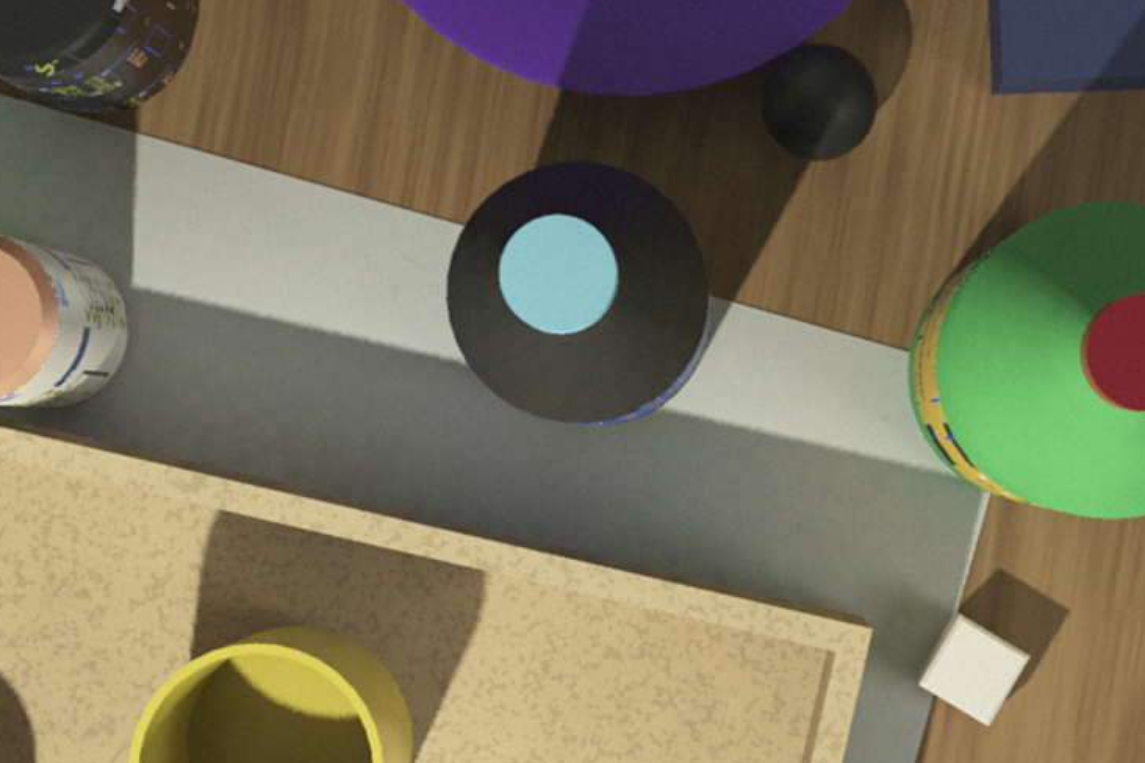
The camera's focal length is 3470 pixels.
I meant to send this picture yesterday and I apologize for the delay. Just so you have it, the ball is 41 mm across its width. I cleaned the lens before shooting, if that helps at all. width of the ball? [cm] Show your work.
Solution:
Real size ~ 4.1 cm (from the question)
There's nothing to calculate: the width is 4.1 cm.
